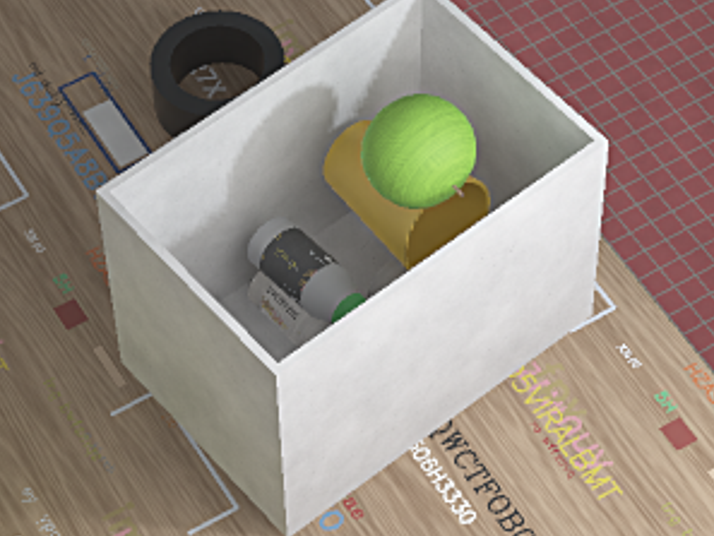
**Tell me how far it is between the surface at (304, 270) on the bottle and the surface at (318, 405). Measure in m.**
roughly 0.16 meters

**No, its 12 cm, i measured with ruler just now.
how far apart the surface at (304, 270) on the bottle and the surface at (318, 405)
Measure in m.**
0.12 meters

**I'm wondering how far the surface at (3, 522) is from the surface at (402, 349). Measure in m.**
roughly 0.25 meters

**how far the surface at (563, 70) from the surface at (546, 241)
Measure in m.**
roughly 1.01 meters

